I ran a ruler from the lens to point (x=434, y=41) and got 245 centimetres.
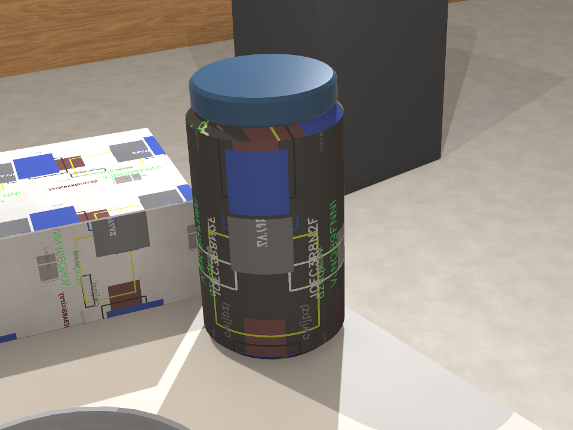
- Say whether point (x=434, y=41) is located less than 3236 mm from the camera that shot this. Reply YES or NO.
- YES.
